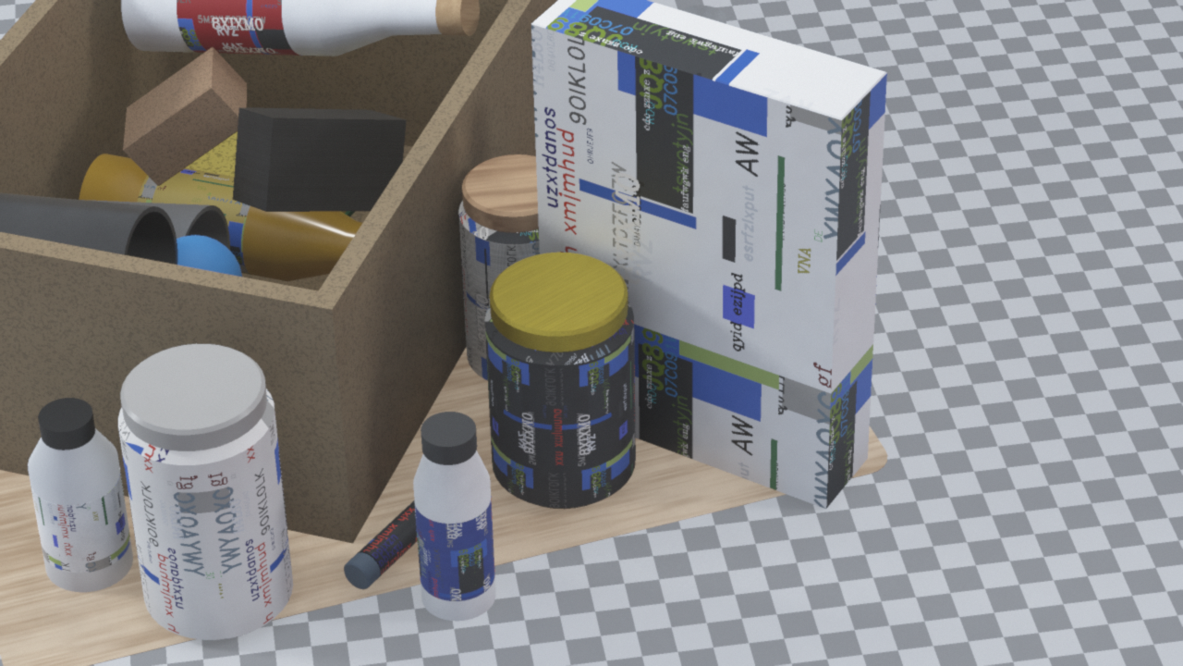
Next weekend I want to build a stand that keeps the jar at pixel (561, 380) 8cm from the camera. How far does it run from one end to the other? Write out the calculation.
Depth ~ 172.3 cm
Opposite edges: (557, 252), (564, 507)
Span in the image = sqrt((564 - 557)**2 + (507 - 252)**2) = 255 px
Focal length ~ 2980 px
Actual span = depth * span in the image / focal length = 172.3 * 255 / 2980 = 14.7 cm
